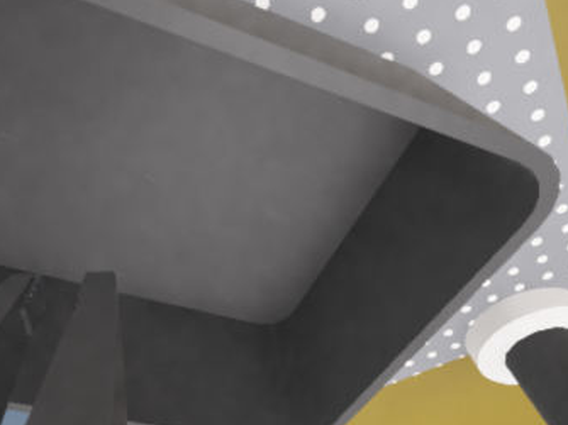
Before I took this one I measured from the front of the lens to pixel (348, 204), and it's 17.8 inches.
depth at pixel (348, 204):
17.8 inches
